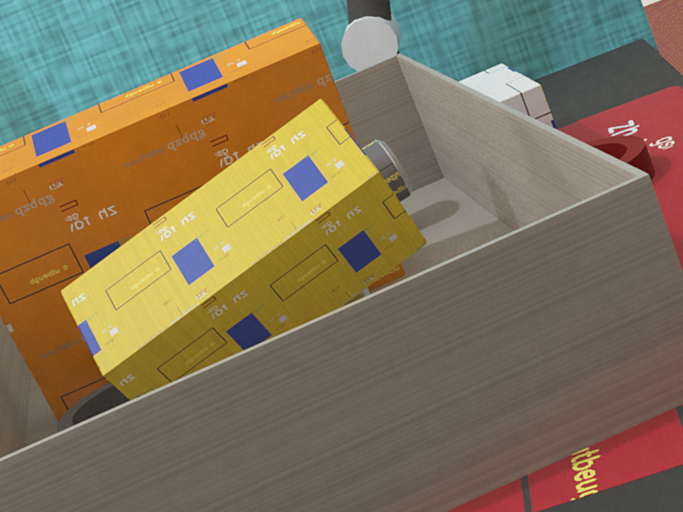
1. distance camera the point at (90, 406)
Approximately 107.2 centimeters.
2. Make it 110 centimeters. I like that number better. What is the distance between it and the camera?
Approximately 107.2 centimeters.
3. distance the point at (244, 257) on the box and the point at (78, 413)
Approximately 28.4 centimeters.
